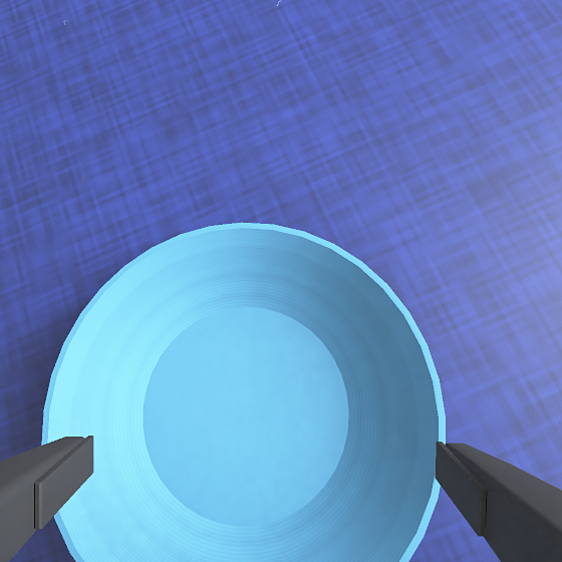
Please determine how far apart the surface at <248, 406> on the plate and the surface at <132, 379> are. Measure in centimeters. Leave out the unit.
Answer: 6.3
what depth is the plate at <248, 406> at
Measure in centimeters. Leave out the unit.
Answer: 20.7
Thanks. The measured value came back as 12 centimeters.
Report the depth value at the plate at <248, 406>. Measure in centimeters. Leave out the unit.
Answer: 12
